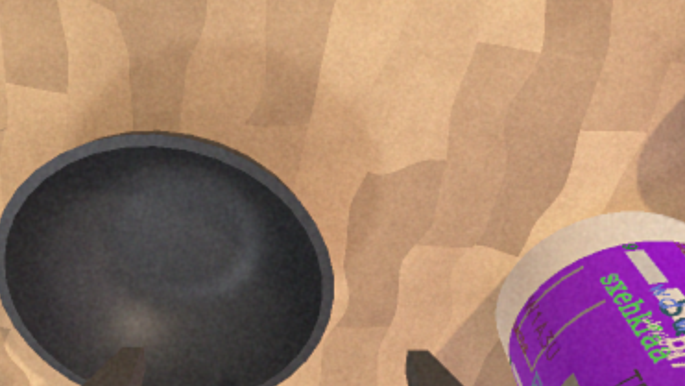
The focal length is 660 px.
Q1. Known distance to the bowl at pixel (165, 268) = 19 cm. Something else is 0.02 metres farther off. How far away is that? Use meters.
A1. 0.21 metres.

